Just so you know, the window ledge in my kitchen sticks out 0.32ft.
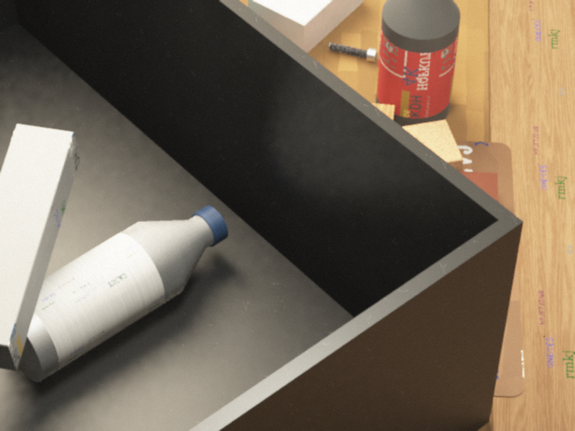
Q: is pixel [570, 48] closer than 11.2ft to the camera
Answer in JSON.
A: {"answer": true}
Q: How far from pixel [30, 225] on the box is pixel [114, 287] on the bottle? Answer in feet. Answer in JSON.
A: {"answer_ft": 0.3}
